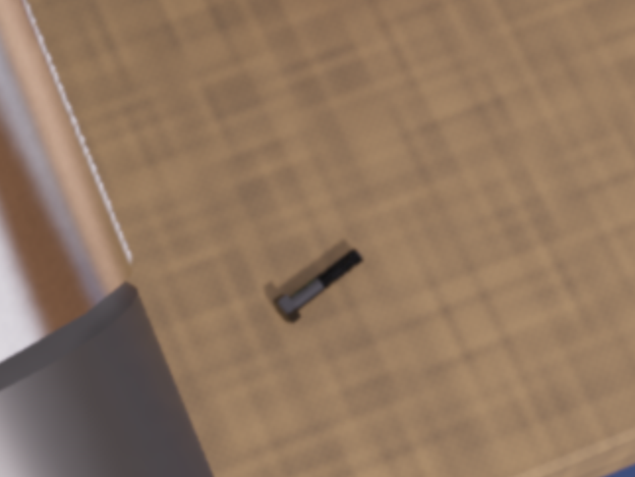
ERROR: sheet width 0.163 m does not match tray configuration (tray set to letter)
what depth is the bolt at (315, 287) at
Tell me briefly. Around 0.495 m.
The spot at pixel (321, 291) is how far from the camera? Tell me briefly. Roughly 0.496 m from the viewpoint.
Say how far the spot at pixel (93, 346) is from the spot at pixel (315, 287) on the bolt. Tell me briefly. approx 0.262 m
